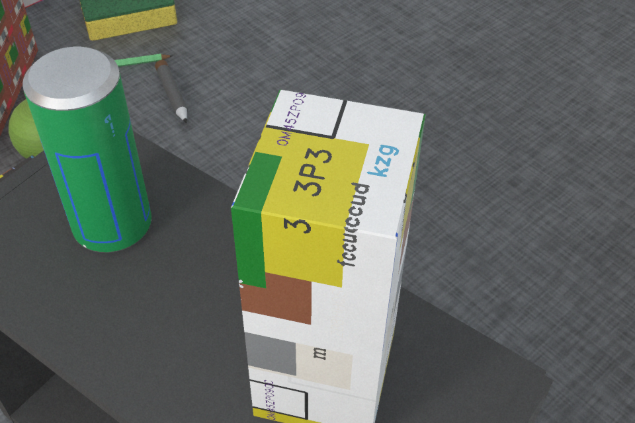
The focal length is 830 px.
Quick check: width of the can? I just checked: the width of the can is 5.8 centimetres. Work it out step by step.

True size ≈ 5.8 cm (given)
So the width is 5.8 cm.
